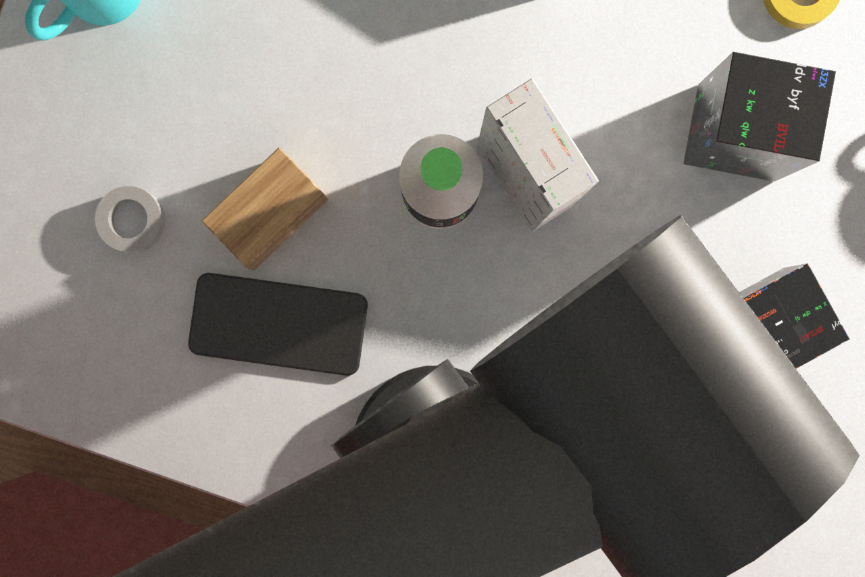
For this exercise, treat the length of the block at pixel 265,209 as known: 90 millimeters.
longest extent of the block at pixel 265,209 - 90 millimeters.
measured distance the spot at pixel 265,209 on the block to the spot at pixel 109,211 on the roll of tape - 142 millimeters.
